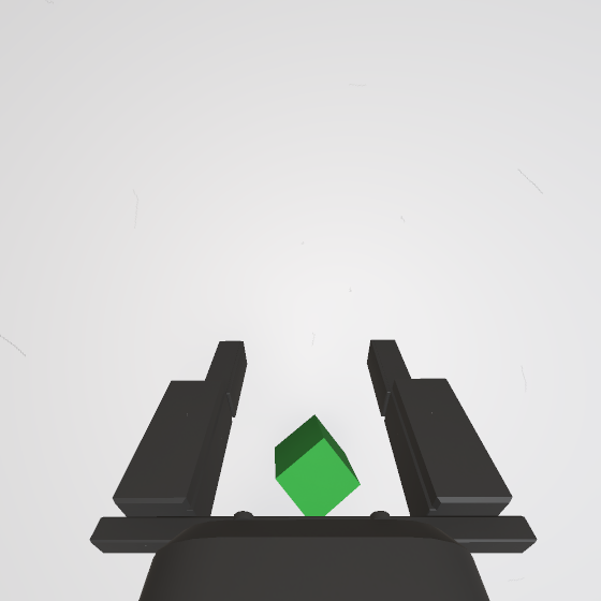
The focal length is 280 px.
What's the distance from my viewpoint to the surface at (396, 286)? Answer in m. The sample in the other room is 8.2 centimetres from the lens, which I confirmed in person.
about 0.169 meters
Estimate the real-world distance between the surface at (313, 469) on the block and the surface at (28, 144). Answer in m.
about 0.227 meters
